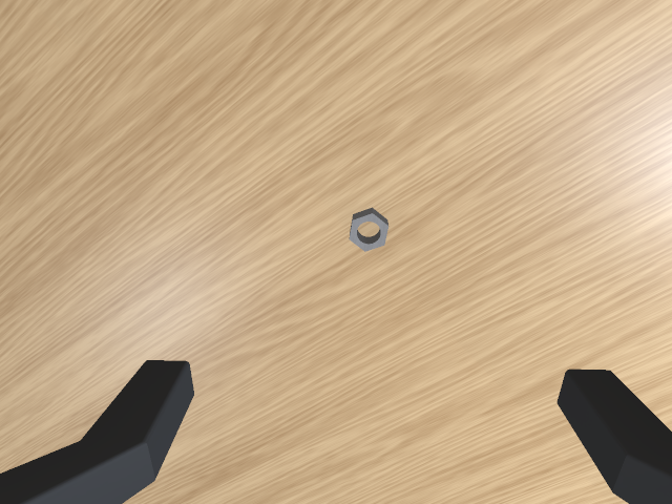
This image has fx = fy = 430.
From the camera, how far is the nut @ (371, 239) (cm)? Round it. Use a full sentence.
Seen from the camera, the nut @ (371, 239) lies at a depth of 19 centimetres.
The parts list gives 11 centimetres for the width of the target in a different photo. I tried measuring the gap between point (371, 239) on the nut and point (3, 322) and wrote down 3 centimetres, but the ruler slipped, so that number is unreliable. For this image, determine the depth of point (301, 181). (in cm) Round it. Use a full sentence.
Relative to the camera, point (301, 181) sits at a depth of 19 centimetres.
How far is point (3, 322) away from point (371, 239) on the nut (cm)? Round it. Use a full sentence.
The direct distance between point (371, 239) on the nut and point (3, 322) works out to 20 centimetres.
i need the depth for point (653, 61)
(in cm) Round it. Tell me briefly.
The camera sees point (653, 61) at a depth of 16 centimetres.
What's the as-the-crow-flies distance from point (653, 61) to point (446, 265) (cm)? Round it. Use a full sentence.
The vector from point (653, 61) to point (446, 265) has a length of 11 centimetres.
